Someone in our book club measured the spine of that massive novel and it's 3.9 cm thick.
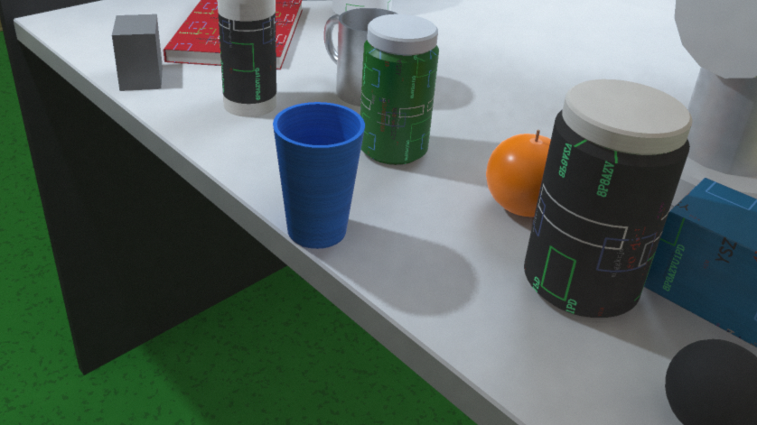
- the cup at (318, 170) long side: 11 cm
